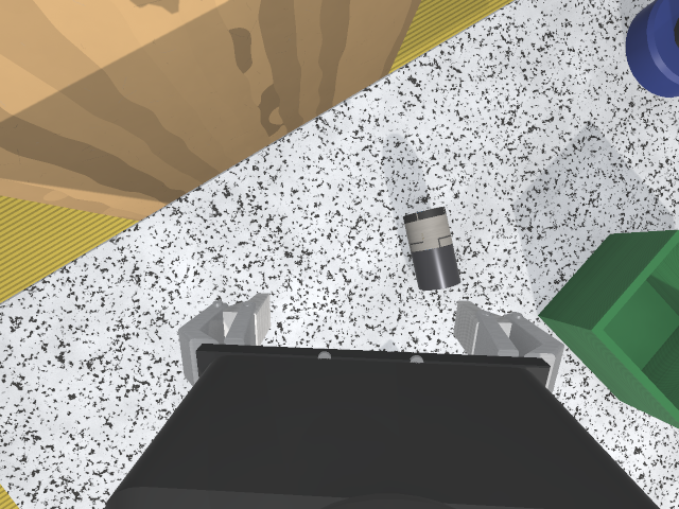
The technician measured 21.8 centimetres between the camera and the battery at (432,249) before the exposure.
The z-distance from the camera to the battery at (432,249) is 21.8 centimetres.
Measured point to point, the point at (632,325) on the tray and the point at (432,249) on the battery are 22.3 centimetres apart.
